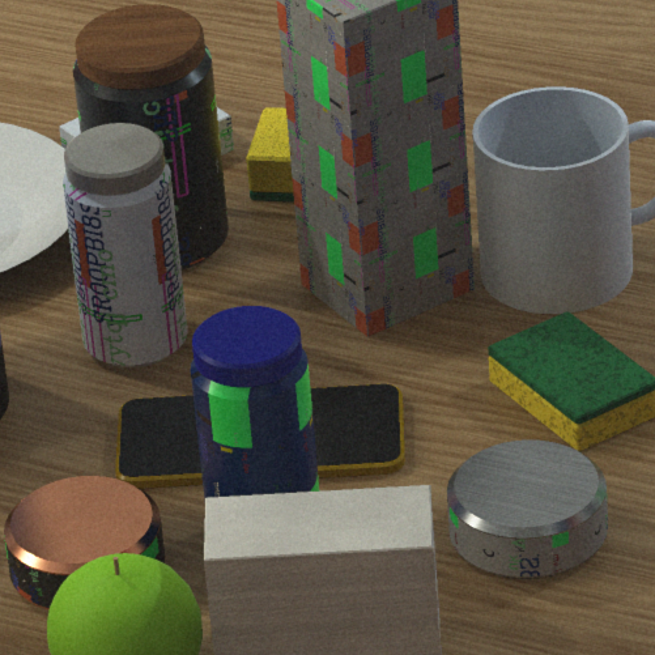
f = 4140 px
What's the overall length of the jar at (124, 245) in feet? 0.5 feet
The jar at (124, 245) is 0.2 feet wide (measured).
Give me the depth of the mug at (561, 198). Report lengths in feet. 7.9 feet
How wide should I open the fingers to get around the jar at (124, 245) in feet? 0.2 feet
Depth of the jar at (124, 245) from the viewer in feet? 7.9 feet
